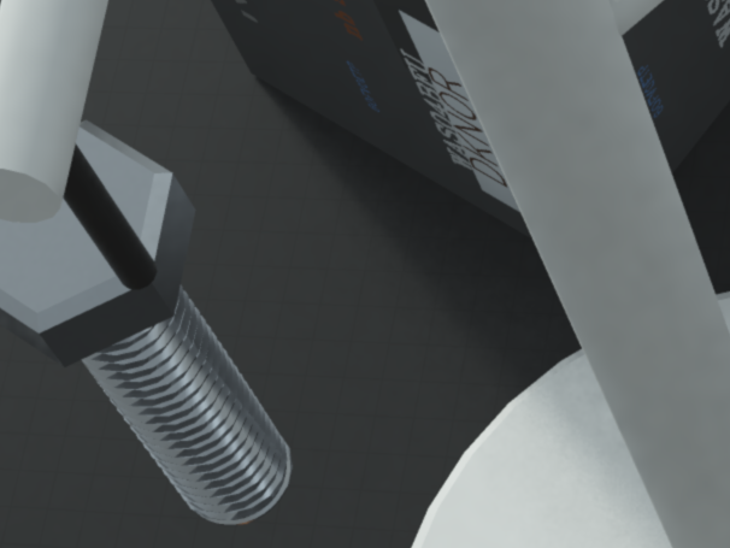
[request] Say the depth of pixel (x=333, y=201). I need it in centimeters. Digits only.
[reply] 69.2
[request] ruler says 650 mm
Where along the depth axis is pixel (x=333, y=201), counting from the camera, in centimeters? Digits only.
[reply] 65
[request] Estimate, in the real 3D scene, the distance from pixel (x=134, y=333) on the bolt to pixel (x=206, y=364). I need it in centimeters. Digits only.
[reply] 2
